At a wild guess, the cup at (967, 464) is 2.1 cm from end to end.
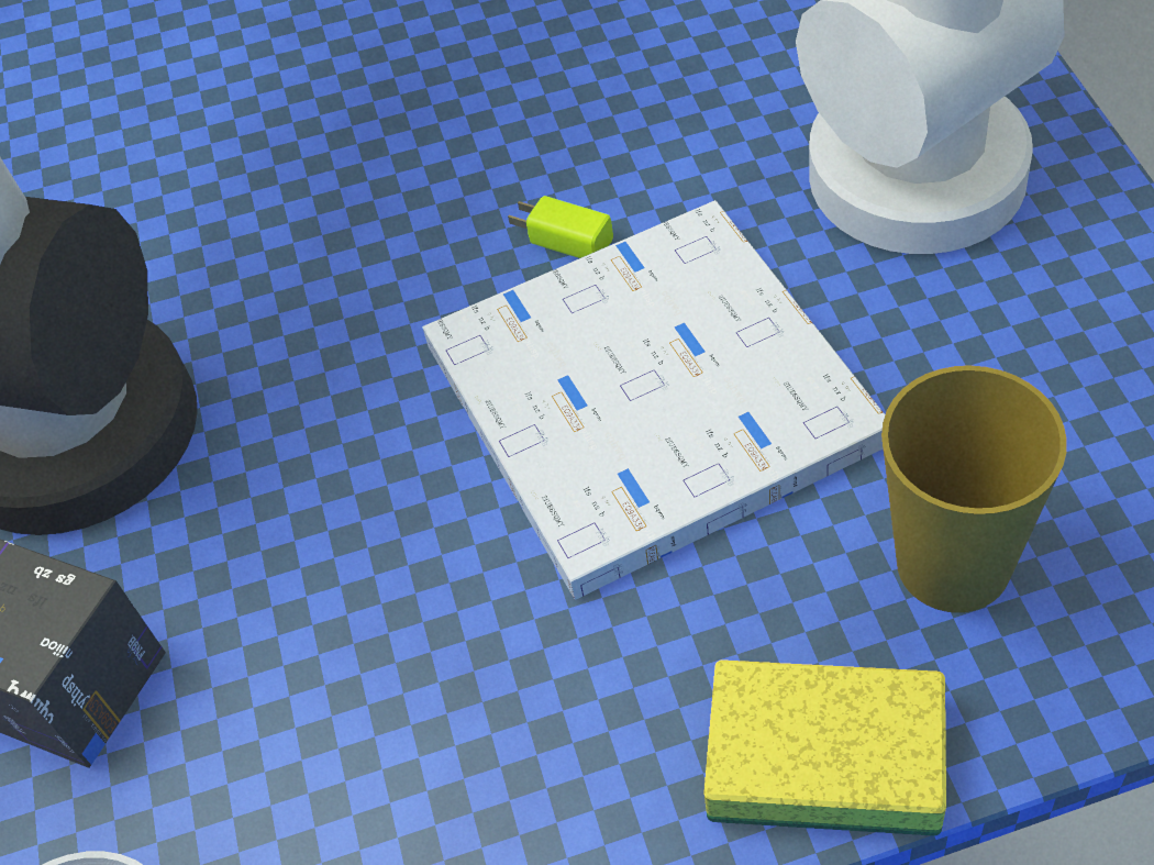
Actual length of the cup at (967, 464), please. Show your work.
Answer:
Distance from the camera ≈ 76.3 cm
Opposite edges: (905, 586), (1005, 371)
Size in the image = √((1005 - 905)² + (586 - 371)²) = 237 px
Focal length ≈ 1550 px
Actual size = distance from the camera · size in the image / focal length = 76.3 · 237 / 1550 = 11.7 cm
